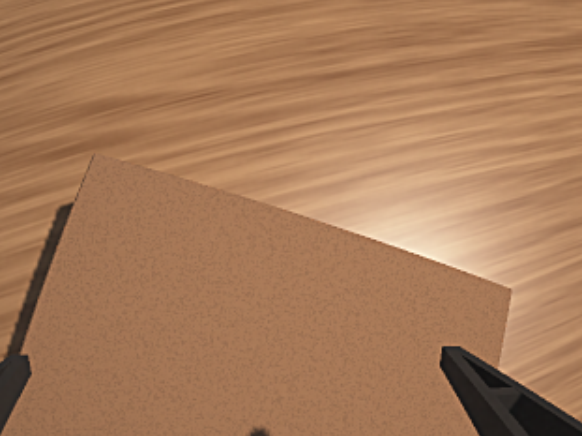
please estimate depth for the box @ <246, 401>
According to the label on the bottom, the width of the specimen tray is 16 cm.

Approx. 19.8 cm

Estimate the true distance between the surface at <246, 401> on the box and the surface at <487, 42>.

Approx. 25.6 cm

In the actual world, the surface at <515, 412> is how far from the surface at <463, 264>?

Approx. 17.2 cm

